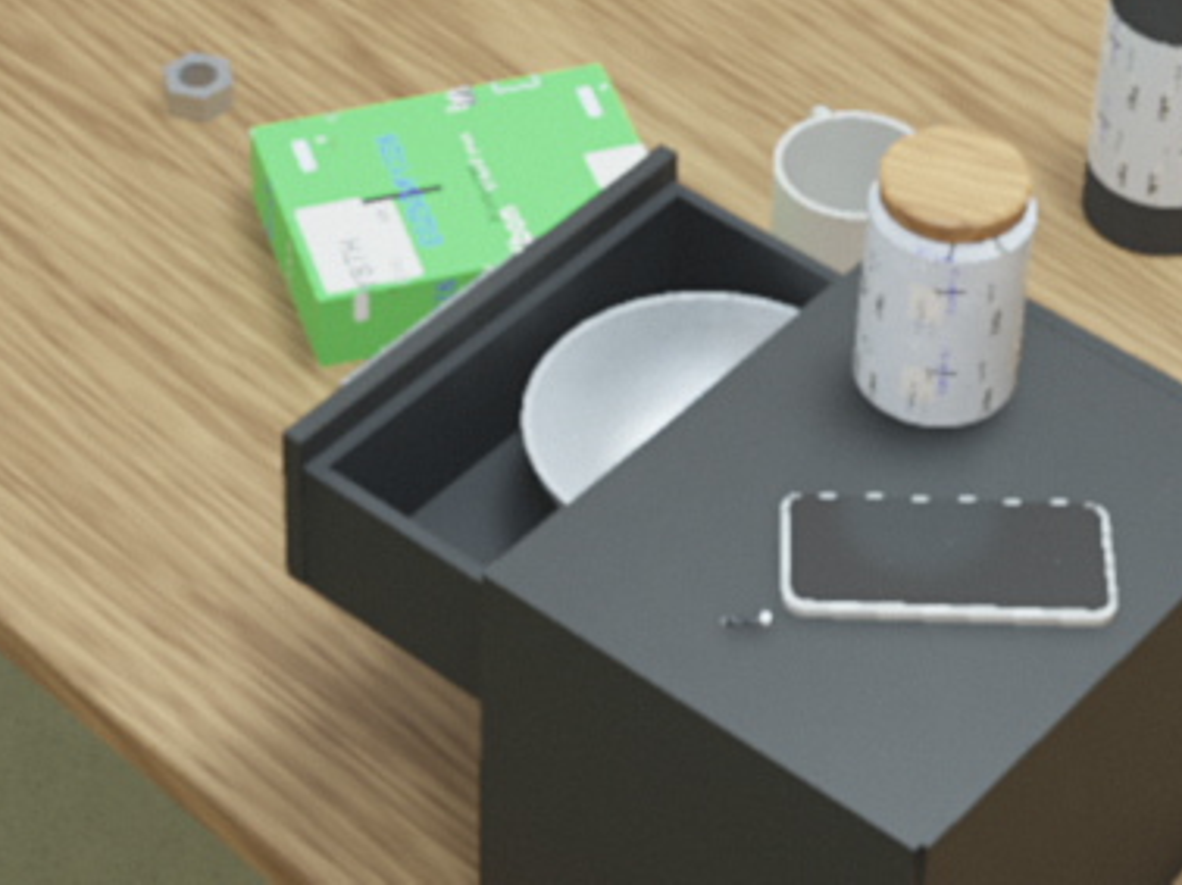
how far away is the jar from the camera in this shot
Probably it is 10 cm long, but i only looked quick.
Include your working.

True size ≈ 14.1 cm
Opposite edges: (925, 424), (962, 129)
Size in pixels = √((962 − 925)² + (424 − 129)²) = 297 px
Focal length ≈ 4110 px
Depth = focal length × true size ÷ size in pixels = 4110 × 14.1 ÷ 297 = 195.1 cm
